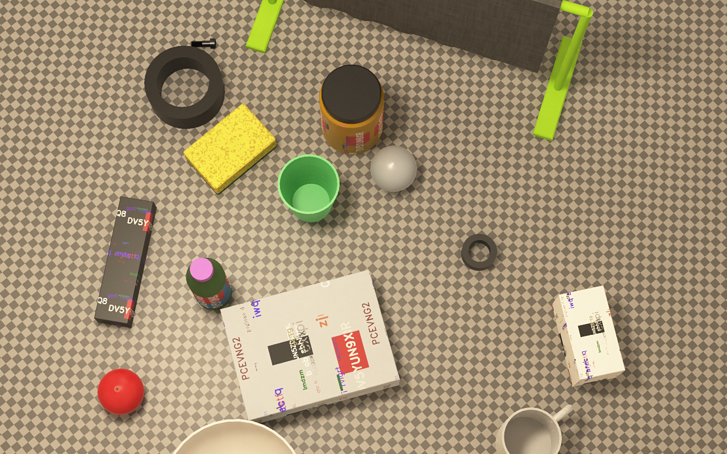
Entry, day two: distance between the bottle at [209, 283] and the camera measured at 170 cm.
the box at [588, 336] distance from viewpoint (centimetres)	174
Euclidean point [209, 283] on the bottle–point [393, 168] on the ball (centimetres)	28
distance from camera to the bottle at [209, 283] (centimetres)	170
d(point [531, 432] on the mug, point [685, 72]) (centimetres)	53
